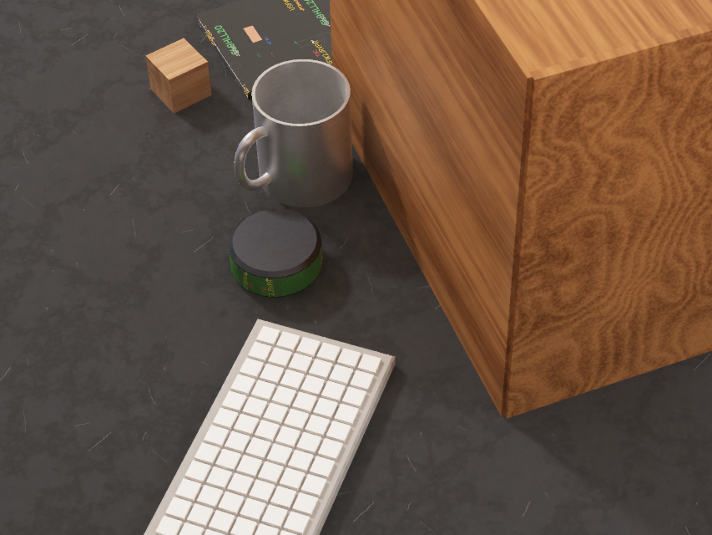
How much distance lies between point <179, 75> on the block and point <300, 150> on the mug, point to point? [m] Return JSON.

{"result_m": 0.191}

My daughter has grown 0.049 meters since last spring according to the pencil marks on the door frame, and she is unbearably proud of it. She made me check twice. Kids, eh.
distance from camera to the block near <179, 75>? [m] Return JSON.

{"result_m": 1.609}

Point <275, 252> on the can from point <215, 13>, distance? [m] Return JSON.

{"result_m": 0.377}

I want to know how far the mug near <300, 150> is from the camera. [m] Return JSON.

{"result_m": 1.49}

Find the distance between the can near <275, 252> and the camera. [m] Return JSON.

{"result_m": 1.462}

